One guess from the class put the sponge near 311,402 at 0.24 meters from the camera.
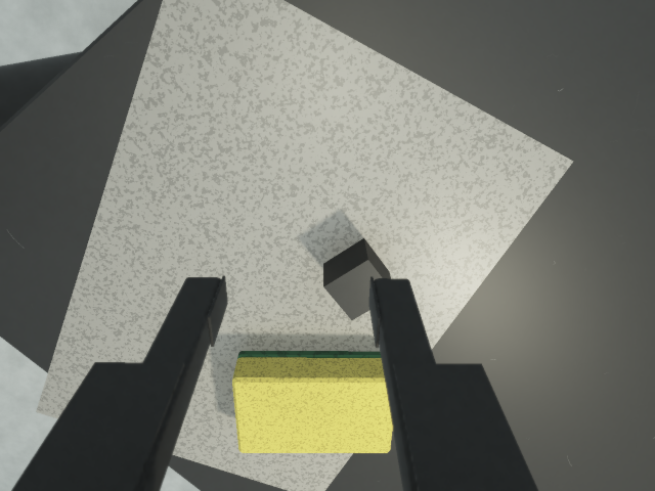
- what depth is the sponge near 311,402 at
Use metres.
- About 0.302 meters.
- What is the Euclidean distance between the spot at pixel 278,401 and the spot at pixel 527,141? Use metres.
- 0.215 meters
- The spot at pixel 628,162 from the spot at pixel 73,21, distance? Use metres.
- I'd say 0.981 meters.
